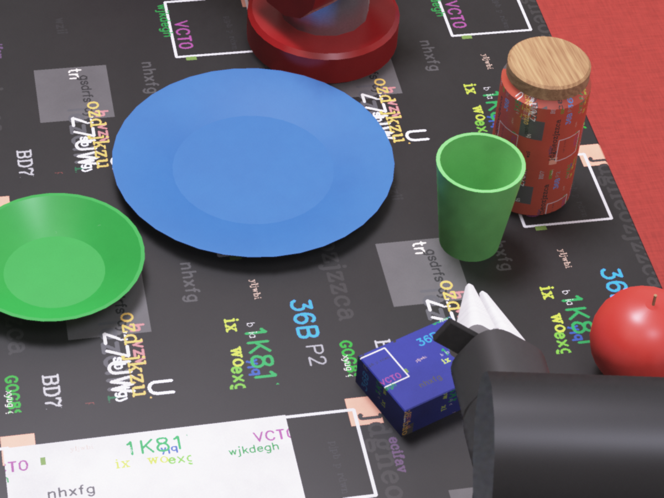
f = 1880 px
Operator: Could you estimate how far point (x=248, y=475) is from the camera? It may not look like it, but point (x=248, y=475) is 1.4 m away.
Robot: 1.4 m
